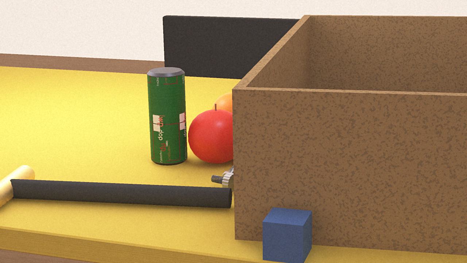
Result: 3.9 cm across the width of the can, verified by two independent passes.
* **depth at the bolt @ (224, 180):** 77.2 cm.
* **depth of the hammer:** 74.3 cm.
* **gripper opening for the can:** 3.9 cm.
